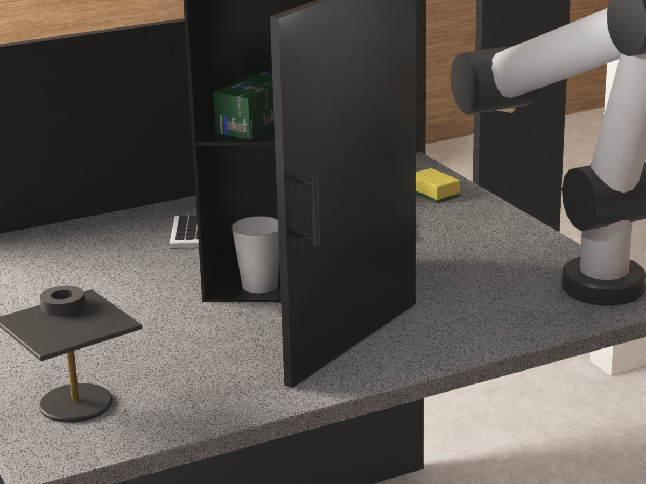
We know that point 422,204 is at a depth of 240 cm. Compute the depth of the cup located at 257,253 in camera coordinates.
about 205 cm
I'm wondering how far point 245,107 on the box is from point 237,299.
about 29 cm
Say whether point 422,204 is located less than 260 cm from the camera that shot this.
yep
